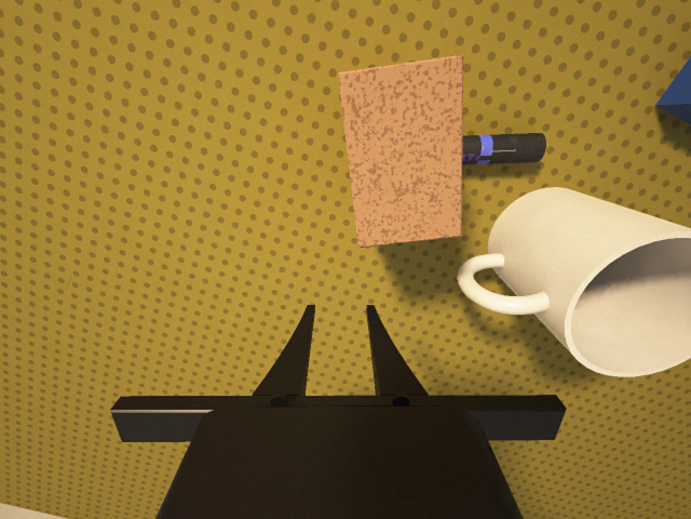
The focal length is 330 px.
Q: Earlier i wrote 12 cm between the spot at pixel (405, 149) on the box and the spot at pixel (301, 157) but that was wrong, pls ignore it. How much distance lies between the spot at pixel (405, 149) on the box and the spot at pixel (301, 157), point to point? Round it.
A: 11 cm
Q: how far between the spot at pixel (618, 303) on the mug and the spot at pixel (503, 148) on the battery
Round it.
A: 12 cm
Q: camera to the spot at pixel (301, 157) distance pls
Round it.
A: 23 cm
